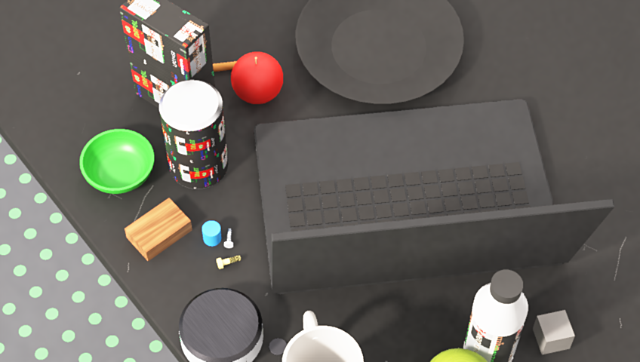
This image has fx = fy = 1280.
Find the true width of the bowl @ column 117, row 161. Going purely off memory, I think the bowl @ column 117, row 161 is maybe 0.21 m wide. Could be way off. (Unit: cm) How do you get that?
Distance from the camera: about 141.8 cm
Edge pixels: (80, 161), (153, 161)
Size in the image = 153 - 80 = 73 px
Actual size = distance from the camera * size in the image / focal length = 141.8 * 73 / 1280 = 8.1 cm
